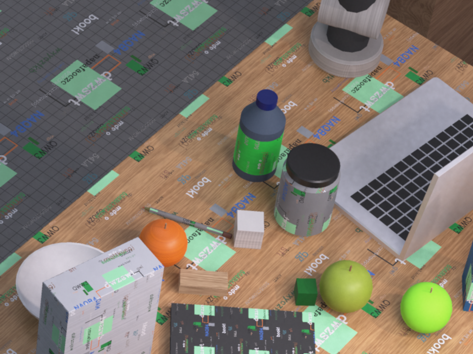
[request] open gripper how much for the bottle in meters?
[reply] approximately 0.06 metres
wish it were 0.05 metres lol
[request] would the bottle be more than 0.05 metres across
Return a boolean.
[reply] true
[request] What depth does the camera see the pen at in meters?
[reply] approximately 3.2 metres
